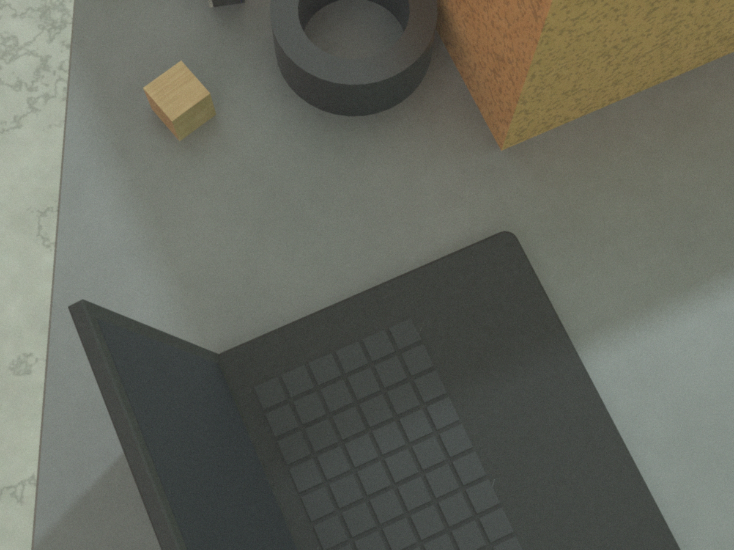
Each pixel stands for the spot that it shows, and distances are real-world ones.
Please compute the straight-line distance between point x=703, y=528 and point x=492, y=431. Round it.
about 15 cm
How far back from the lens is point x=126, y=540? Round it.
about 64 cm
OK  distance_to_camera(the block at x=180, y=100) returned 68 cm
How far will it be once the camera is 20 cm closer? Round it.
48 cm
